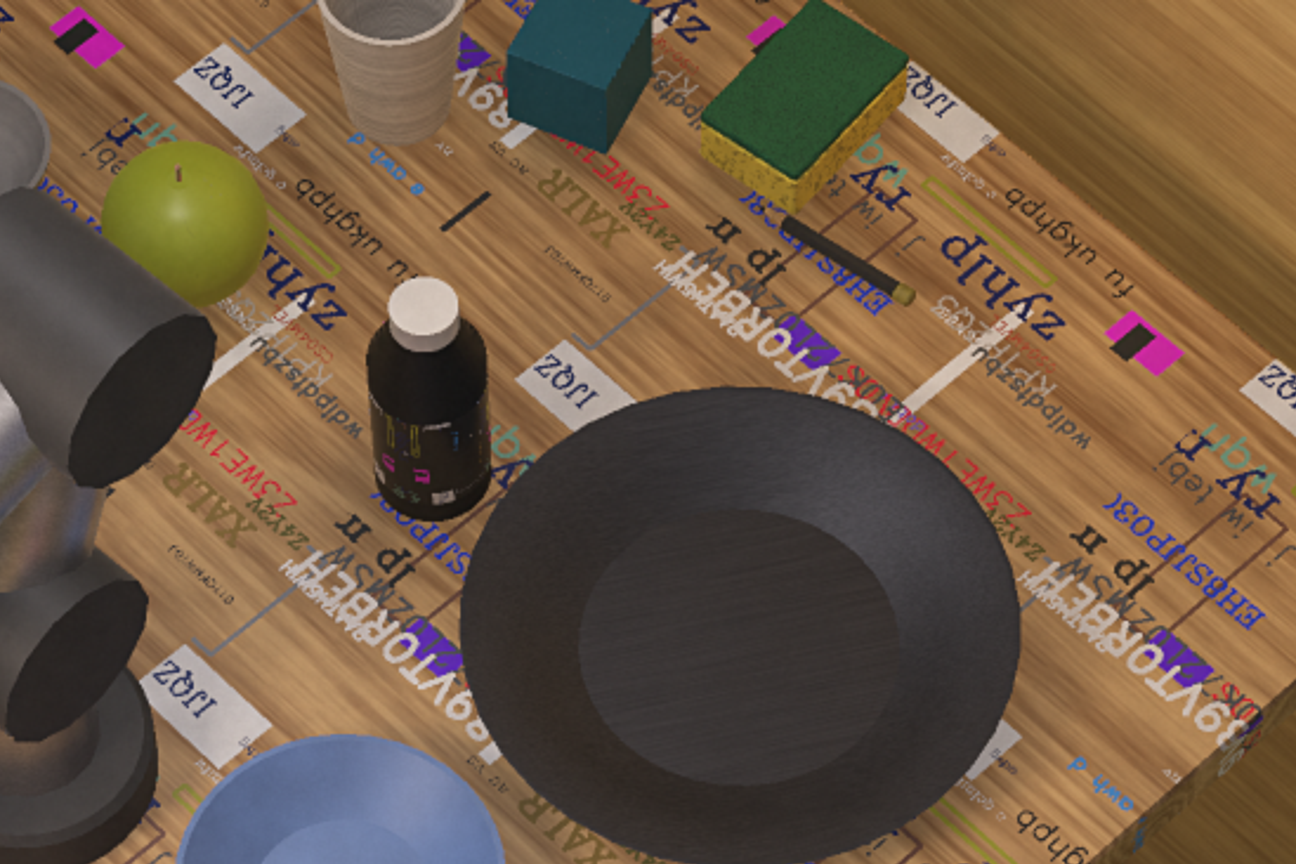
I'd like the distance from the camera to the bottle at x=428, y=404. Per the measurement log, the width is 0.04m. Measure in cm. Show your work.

Actual span: about 4.0 cm, as given
Edges: (368, 401), (486, 396)
Span in pixels = sqrt((486 - 368)^2 + (401 - 396)^2) = 118 px
Focal length: about 5380 px
Distance from the camera = focal length * actual span / span in pixels = 5380 * 4.0 / 118 = 182.4 cm
